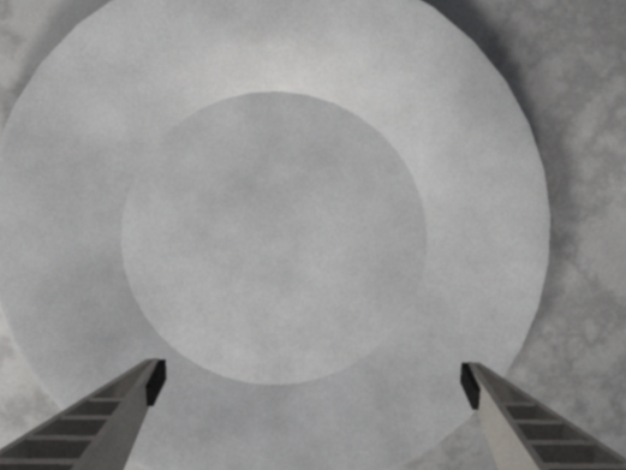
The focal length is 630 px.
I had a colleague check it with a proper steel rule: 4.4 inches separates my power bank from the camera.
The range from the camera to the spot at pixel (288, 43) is 10.3 inches.
